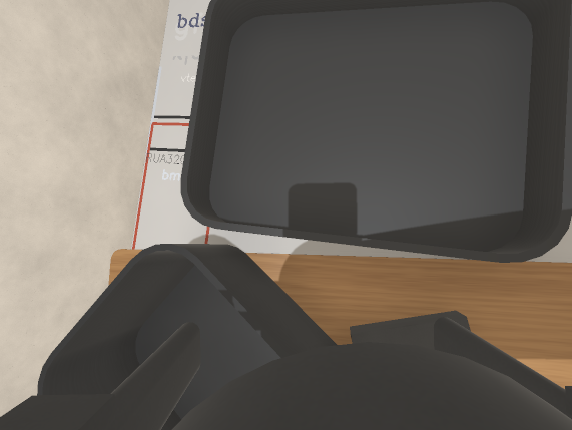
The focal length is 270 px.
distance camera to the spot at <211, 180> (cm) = 26
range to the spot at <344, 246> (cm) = 23
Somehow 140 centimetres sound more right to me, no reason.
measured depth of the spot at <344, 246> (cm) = 23
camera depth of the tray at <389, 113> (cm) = 23
